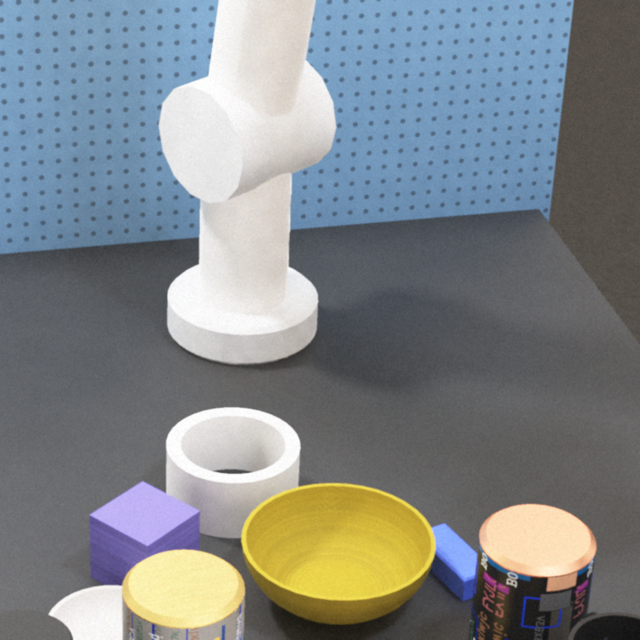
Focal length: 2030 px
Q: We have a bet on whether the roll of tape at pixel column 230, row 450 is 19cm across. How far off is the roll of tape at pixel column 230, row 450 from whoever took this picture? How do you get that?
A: Actual size ≈ 9.4 cm
Opposite edges: (166, 472), (298, 472)
Size in the image = 298 - 166 = 132 px
Depth = focal length × actual size / size in the image = 2030 × 9.4 / 132 = 144.6 cm
